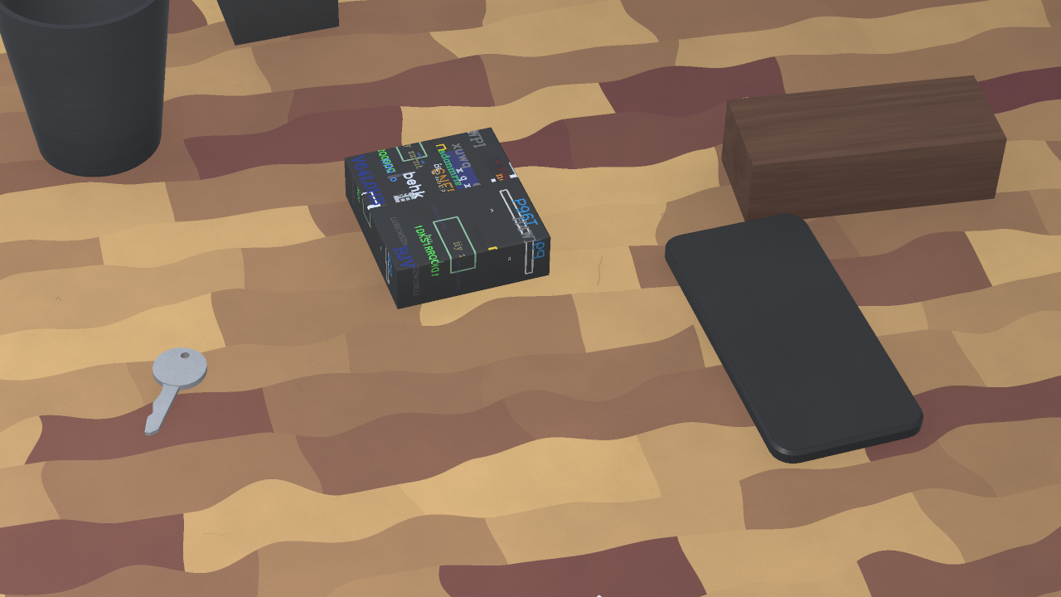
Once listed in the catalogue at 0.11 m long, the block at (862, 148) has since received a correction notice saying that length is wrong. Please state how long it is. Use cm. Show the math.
Distance ≈ 113.7 cm
Edges: (722, 163), (1004, 135)
Size in pixels = √((1004 - 722)² + (163 - 135)²) = 283 px
Focal length ≈ 2360 px
Actual size = distance · size in pixels / focal length = 113.7 · 283 / 2360 = 13.6 cm
